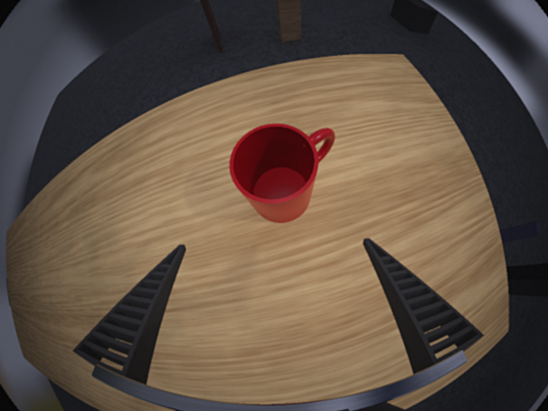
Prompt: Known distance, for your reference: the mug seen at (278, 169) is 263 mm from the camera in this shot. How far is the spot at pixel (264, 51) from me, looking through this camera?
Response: 1810 mm

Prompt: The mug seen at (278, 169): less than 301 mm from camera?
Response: yes

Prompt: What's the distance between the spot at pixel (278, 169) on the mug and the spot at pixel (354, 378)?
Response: 304 mm

